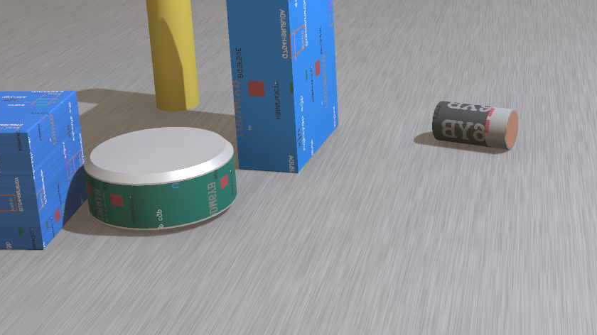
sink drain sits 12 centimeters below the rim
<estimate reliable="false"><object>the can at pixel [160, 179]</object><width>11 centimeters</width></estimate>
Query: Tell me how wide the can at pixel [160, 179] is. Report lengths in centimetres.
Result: 8.2 centimeters
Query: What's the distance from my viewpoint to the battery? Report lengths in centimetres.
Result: 65.2 centimeters
